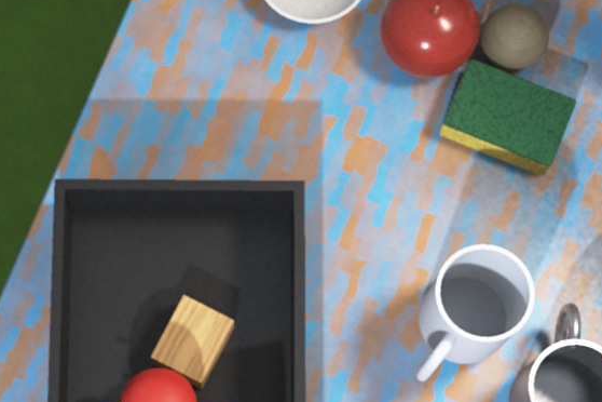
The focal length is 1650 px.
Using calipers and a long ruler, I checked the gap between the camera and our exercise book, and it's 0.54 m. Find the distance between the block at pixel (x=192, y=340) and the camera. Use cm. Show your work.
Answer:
Actual size ~ 4.8 cm
Edge pixels: (166, 327), (218, 355)
Size in pixels = sqrt((218 - 166)**2 + (355 - 327)**2) = 59 px
Distance from the camera = focal length * actual size / size in pixels = 1650 * 4.8 / 59 = 134.2 cm
